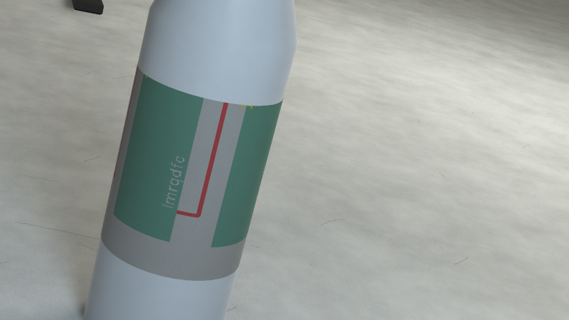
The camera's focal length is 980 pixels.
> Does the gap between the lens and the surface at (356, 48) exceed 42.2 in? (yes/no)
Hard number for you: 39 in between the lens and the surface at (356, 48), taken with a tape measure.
no
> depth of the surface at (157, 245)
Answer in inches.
12.6 in.
